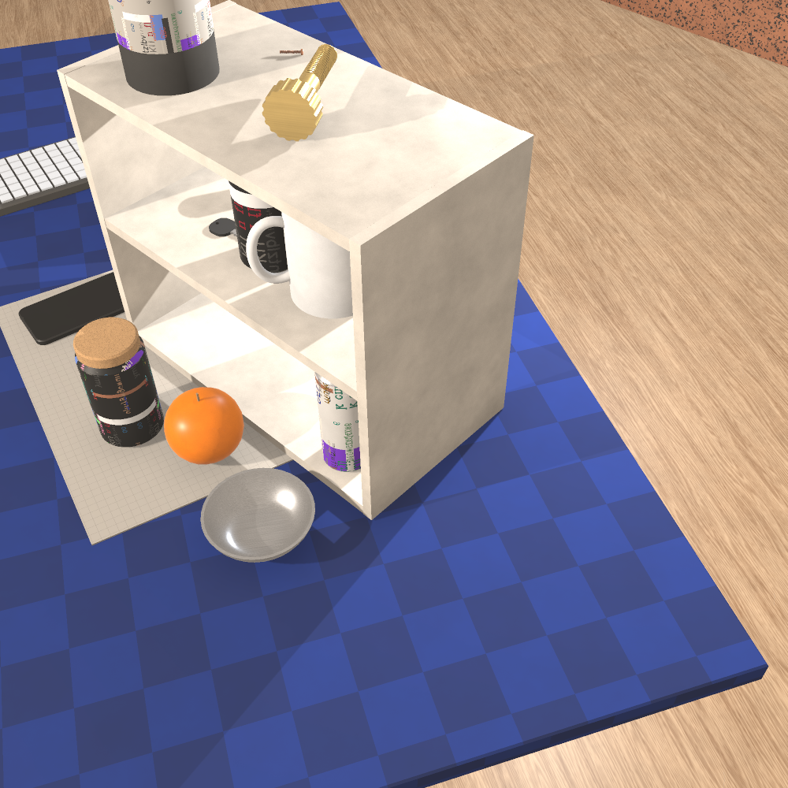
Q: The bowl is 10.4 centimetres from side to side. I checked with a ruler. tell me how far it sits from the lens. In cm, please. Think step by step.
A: True size = 10.4 cm, as given
Opposite edges: (201, 515), (314, 515)
Size in the image = 314 - 201 = 113 px
Focal length: about 940 px
Distance = focal length * true size / size in the image = 940 * 10.4 / 113 = 86.5 cm
